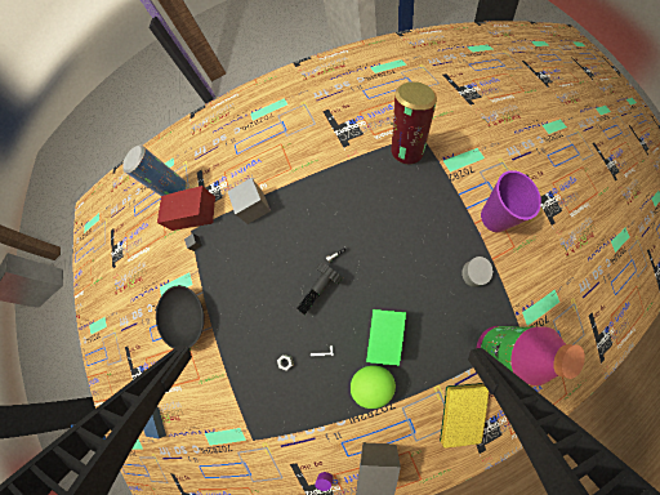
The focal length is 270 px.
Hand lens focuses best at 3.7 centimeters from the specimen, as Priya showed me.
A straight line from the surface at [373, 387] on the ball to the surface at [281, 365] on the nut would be 13.5 centimeters long.
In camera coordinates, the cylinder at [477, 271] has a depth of 32.3 centimeters.
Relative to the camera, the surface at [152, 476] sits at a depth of 32.2 centimeters.
